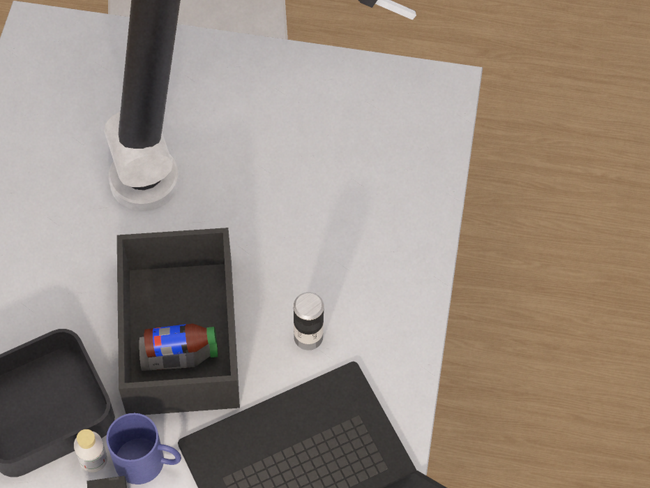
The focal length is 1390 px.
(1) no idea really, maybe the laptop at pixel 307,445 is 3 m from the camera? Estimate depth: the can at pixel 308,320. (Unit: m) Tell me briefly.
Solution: 2.42 m, roughly.
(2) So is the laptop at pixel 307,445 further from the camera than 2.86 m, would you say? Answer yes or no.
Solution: no
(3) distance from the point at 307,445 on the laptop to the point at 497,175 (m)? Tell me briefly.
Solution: Around 1.53 m.
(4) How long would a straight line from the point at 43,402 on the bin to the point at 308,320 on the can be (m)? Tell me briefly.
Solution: Around 0.49 m, point to point.
